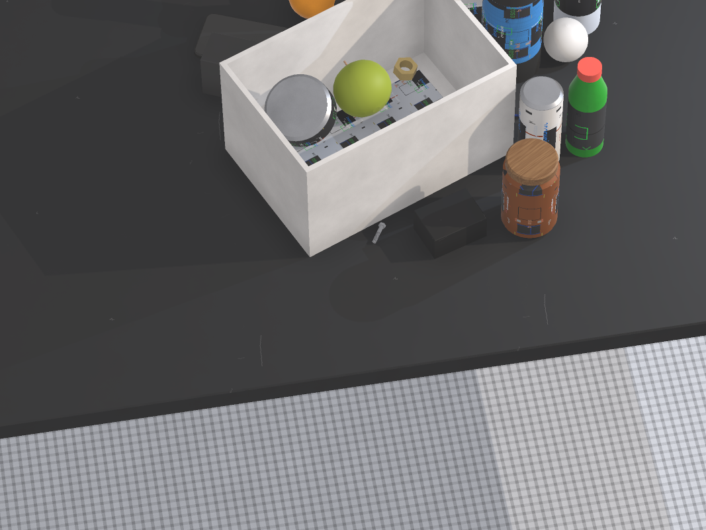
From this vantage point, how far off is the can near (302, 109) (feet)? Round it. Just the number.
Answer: 13
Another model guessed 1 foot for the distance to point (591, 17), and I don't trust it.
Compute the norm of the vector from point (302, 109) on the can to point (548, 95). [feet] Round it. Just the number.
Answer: 1
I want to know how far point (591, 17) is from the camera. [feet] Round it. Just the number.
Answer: 14
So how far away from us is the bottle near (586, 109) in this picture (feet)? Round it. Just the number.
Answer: 13
